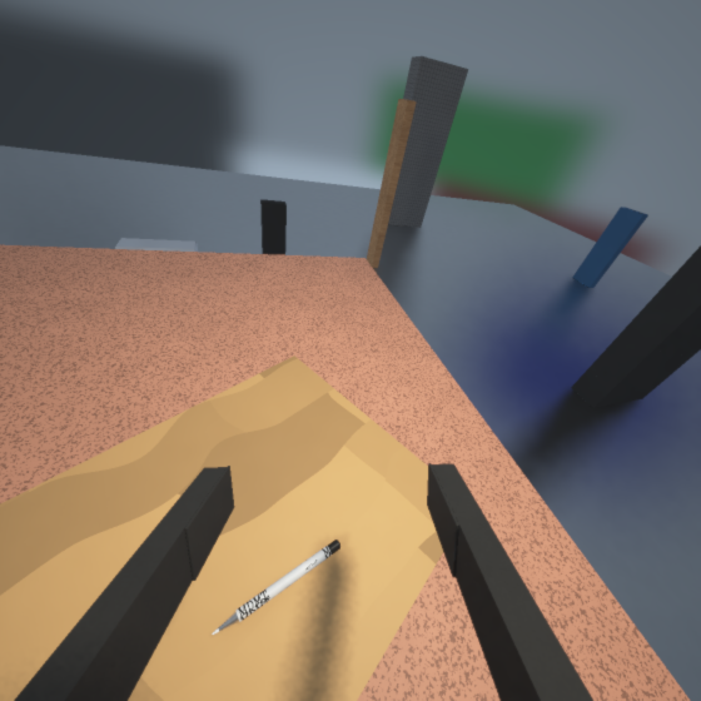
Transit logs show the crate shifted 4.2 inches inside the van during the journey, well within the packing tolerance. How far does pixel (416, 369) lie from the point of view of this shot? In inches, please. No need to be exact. Roughly 16 inches.
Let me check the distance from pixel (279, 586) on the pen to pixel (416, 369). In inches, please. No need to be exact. Roughly 11 inches.
